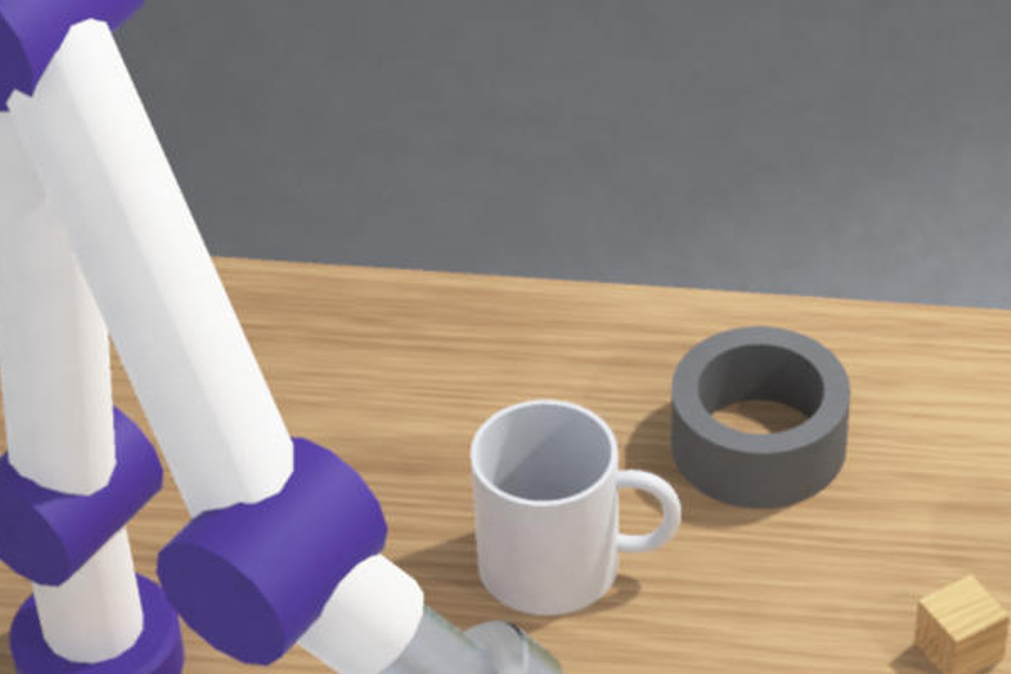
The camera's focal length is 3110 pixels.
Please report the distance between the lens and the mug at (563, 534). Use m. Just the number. 1.75
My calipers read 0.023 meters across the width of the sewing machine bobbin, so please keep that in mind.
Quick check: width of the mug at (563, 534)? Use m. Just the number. 0.11
